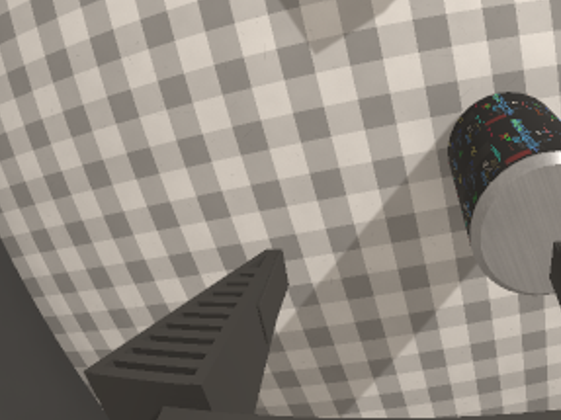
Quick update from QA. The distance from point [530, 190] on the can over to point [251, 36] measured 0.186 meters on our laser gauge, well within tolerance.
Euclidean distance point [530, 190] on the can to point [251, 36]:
0.186 meters
